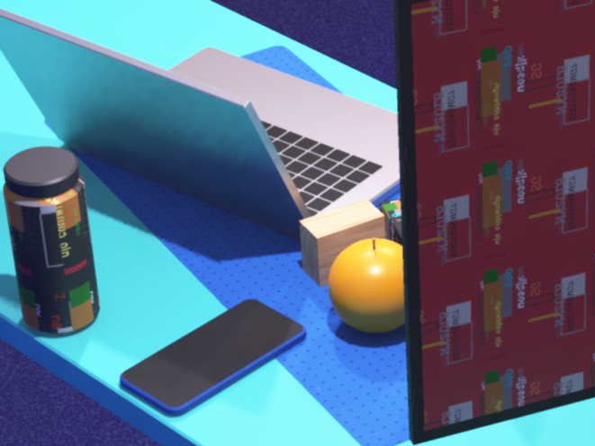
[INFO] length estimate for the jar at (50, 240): 0.5 feet
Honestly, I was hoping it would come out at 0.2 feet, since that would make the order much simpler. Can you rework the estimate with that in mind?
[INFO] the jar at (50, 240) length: 0.5 feet
